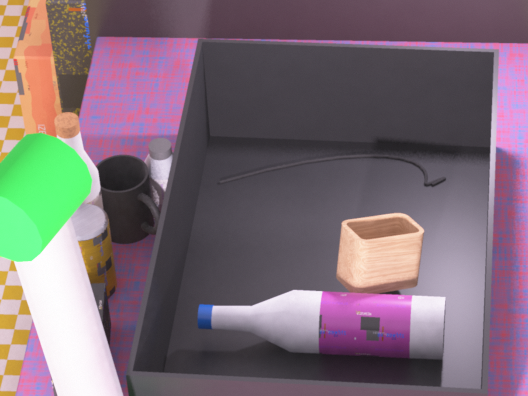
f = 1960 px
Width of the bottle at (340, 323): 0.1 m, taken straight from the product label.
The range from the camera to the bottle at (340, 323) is 3.11 m.
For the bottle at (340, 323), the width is 0.1 m.
